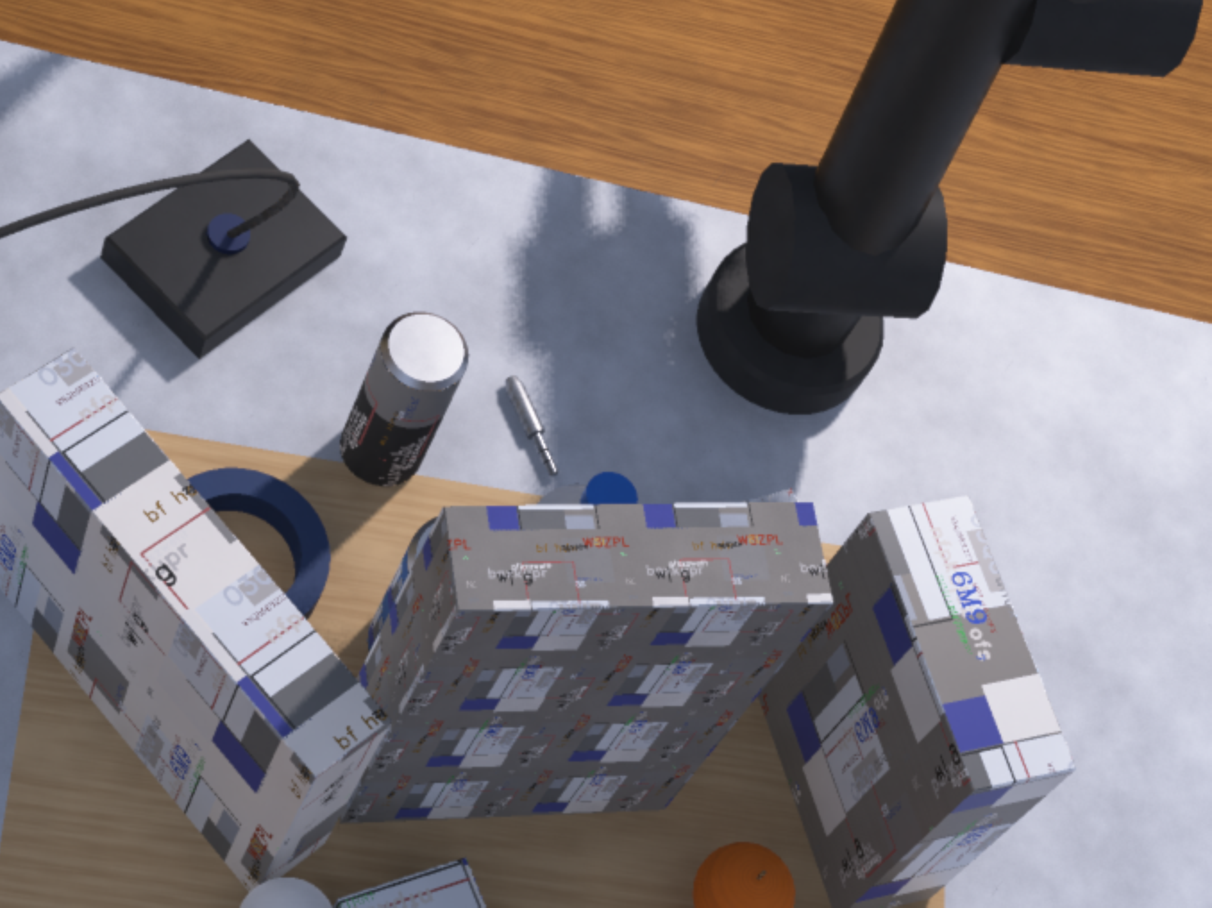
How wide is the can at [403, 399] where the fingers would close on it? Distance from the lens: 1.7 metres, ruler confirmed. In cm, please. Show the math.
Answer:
Distance = 170.0 cm (from the question)
Endpoints: (364, 381), (442, 417)
Apparent span = √((442 - 364)² + (417 - 381)²) = 86 px
Focal length ≈ 2870 px
Physical span = distance × apparent span / focal length = 170.0 × 86 / 2870 = 5.1 cm
